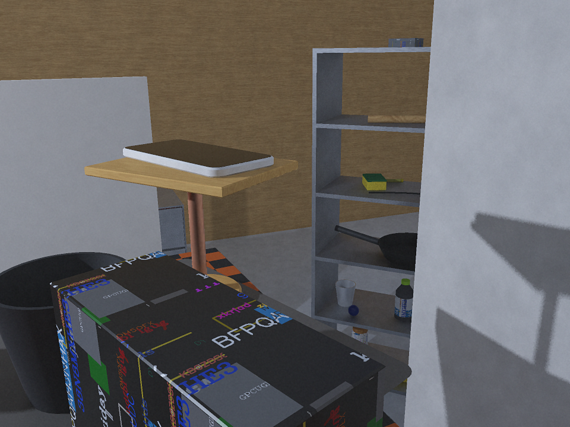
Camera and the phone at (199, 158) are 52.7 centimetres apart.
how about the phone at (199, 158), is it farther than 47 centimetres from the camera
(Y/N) Y
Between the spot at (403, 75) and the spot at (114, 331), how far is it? 436.8 centimetres
